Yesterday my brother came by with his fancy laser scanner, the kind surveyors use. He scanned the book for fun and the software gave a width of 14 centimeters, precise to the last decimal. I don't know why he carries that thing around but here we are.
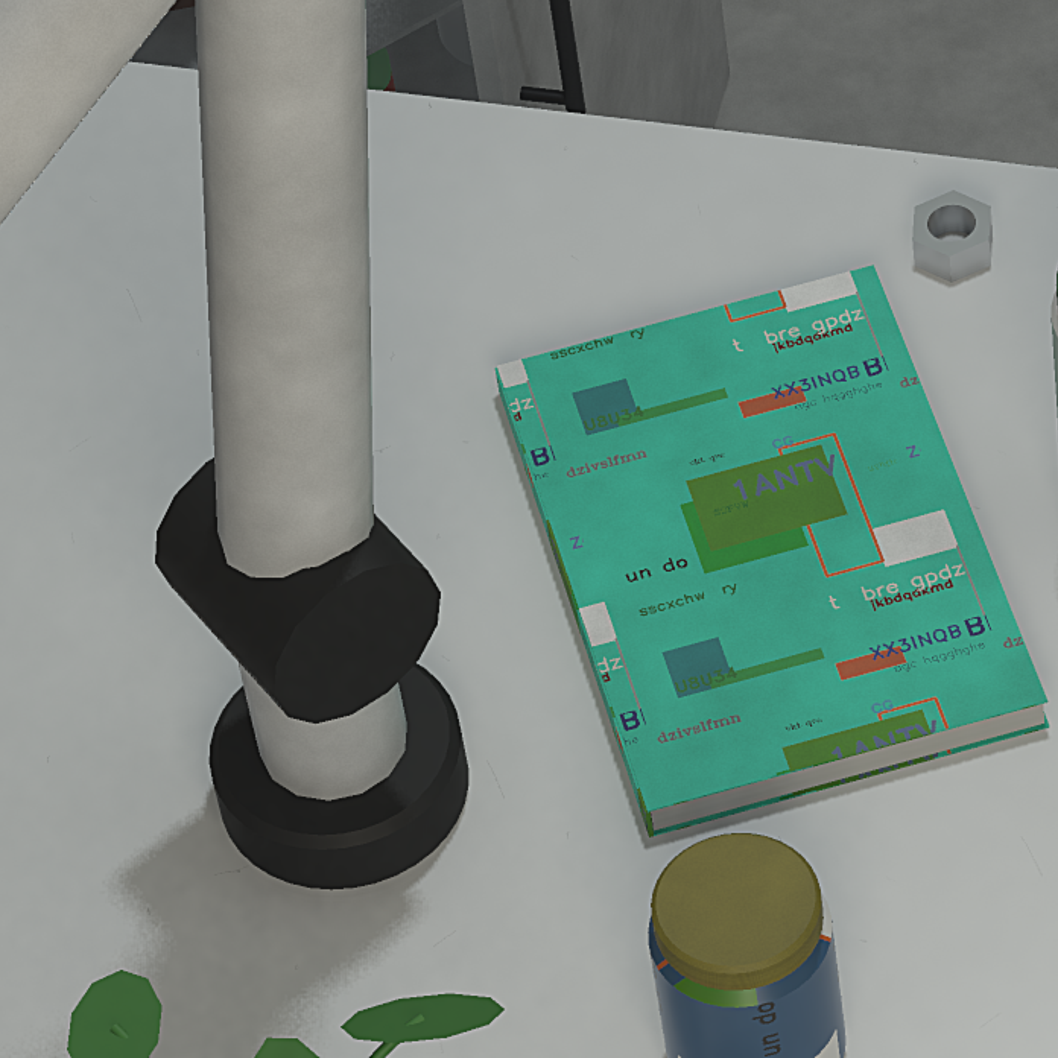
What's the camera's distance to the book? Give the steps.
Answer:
Physical span = 14.0 cm (from the question)
Edges: (573, 613), (959, 483)
Span in pixels = √((959 − 573)² + (613 − 483)²) = 407 px
Focal length ≈ 6010 px
Distance from the camera = focal length × physical span / span in pixels = 6010 × 14.0 / 407 = 206.7 cm
